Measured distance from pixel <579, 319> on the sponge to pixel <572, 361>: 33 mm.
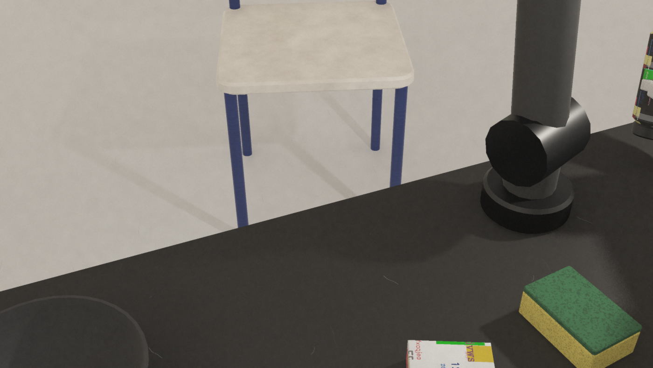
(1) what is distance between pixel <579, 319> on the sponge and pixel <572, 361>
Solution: 33 mm
